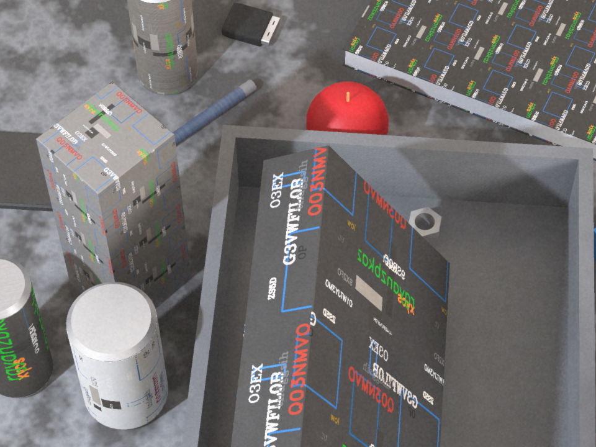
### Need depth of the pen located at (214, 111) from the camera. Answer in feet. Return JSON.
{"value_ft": 5}

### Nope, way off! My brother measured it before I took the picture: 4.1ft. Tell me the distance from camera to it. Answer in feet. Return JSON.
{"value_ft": 4.1}

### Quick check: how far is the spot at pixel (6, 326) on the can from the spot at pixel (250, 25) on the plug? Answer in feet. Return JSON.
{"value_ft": 1.1}

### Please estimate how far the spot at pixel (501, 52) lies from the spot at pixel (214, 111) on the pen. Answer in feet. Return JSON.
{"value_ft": 0.7}

